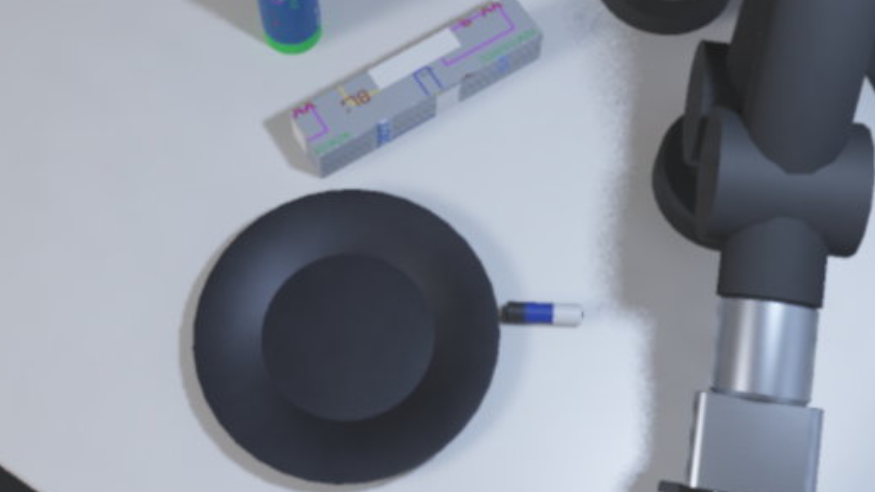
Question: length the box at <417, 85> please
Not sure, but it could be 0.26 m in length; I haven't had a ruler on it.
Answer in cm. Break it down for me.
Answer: Distance from the camera ≈ 95.6 cm
Opposite edges: (301, 148), (531, 20)
Size in pixels = √((531 - 301)² + (148 - 20)²) = 263 px
Focal length ≈ 1360 px
Actual size = distance from the camera × size in pixels / focal length = 95.6 × 263 / 1360 = 18.5 cm
